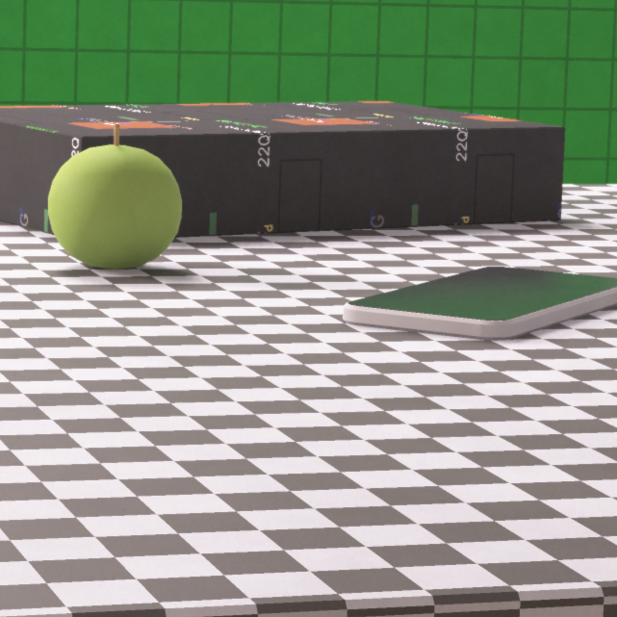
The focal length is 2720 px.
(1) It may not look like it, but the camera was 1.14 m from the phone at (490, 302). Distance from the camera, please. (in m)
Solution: 1.14
